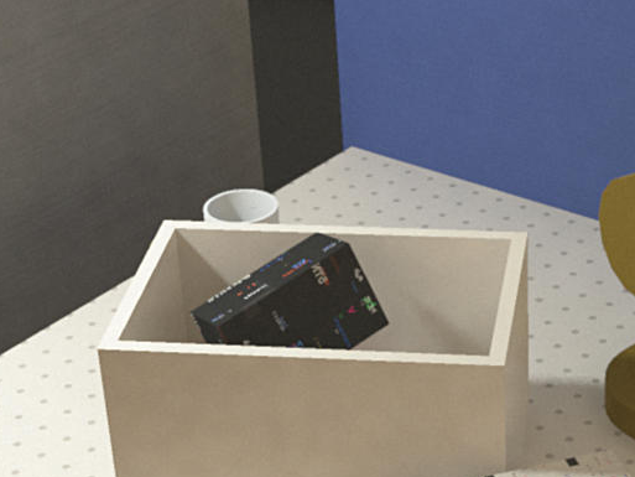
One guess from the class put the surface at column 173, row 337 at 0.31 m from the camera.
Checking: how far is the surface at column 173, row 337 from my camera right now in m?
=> 1.57 m
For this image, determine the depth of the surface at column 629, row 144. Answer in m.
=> 1.82 m
